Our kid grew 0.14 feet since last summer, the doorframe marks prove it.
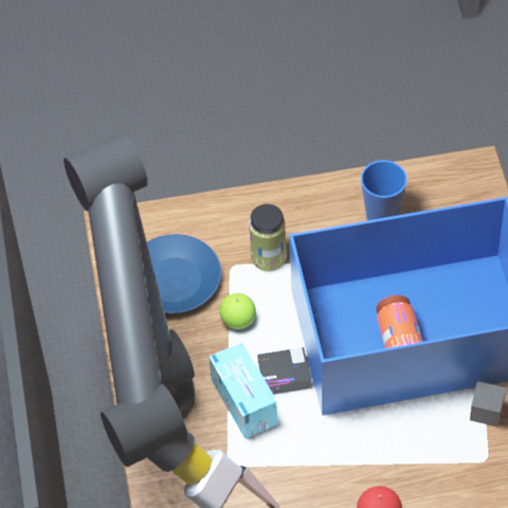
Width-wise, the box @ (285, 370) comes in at 0.3 feet.
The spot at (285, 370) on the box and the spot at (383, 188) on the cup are 1.4 feet apart.
